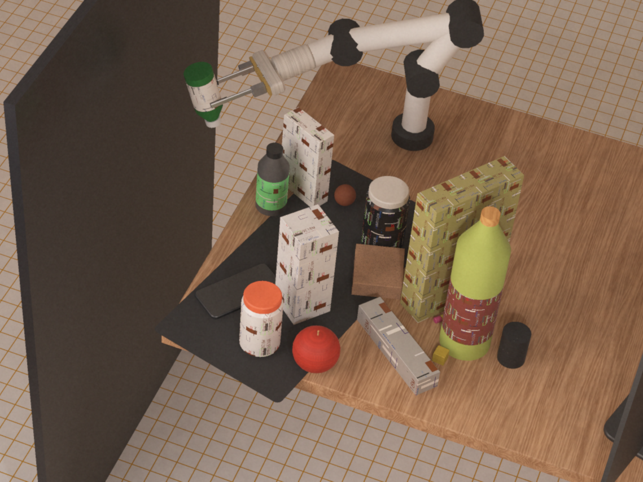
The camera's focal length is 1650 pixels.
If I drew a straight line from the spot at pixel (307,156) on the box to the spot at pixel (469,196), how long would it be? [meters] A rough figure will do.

Around 0.4m

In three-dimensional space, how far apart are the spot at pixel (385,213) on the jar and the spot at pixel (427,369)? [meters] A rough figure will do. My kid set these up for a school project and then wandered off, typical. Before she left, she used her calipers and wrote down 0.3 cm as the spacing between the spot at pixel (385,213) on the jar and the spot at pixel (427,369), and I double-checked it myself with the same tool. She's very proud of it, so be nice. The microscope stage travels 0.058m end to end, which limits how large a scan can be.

It looks closer to 0.3m, so I'd double-check that 0.3 cm.

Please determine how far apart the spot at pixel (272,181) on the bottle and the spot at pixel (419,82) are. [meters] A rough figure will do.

Around 0.3m

